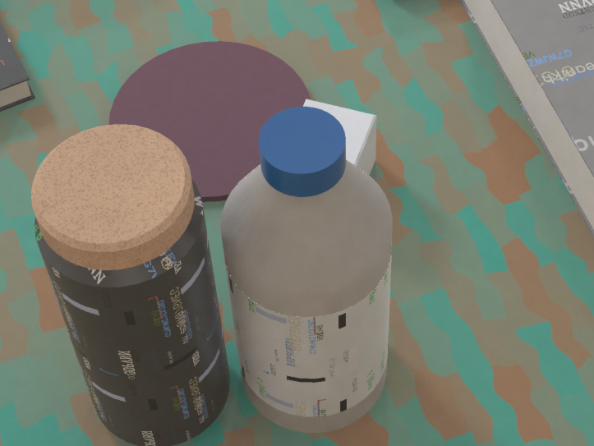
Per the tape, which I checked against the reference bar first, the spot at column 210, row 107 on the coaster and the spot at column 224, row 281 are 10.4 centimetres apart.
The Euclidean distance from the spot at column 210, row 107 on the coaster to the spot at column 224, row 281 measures 10.4 centimetres.
